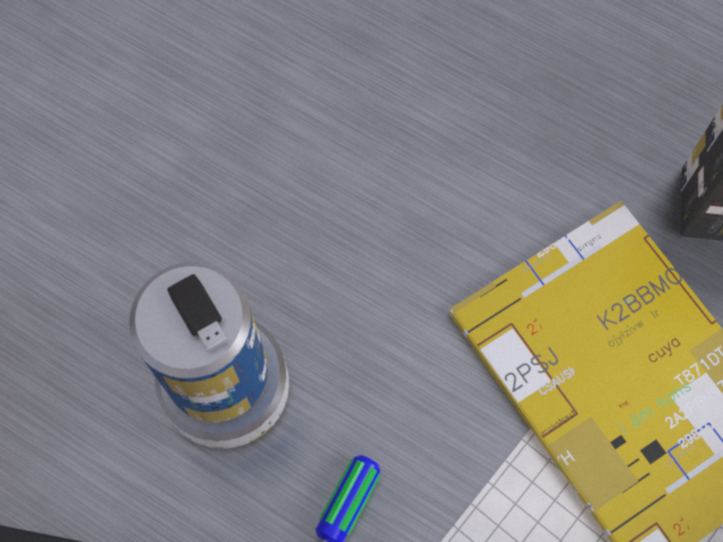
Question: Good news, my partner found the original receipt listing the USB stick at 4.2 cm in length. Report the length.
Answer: 4.2 cm

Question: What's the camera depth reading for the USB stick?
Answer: 59.7 cm

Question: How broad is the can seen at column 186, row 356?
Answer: 6.2 cm

